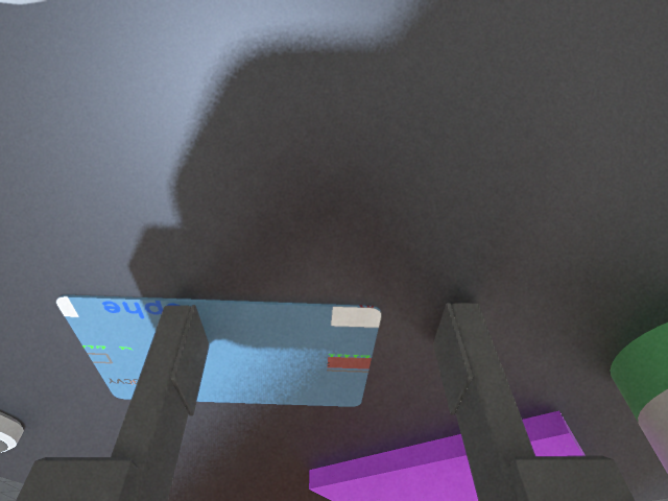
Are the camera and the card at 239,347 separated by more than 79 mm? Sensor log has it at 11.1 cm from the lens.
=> Yes
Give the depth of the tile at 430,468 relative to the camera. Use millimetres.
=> The depth is 154 mm.
